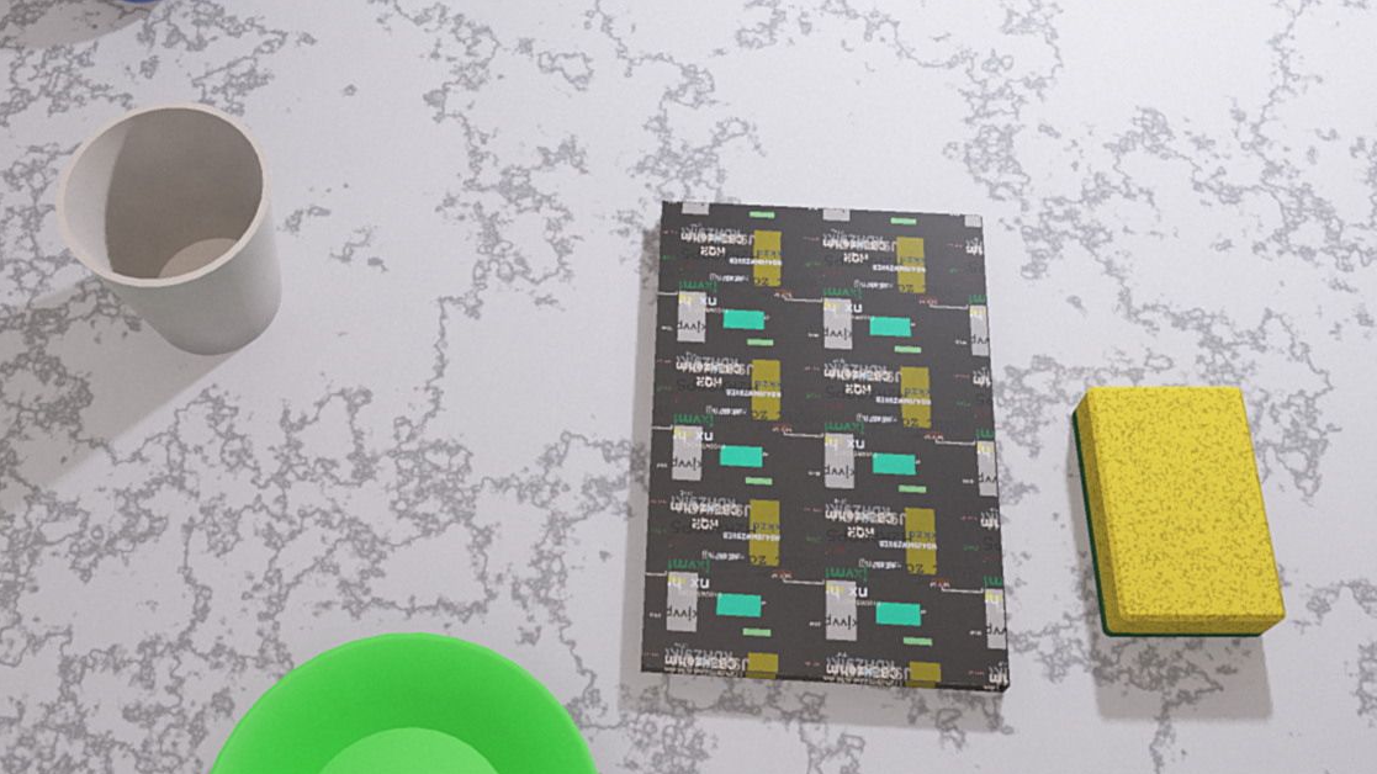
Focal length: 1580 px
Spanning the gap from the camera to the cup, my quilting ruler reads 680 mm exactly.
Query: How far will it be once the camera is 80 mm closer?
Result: 600 mm.
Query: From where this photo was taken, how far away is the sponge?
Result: 610 mm.
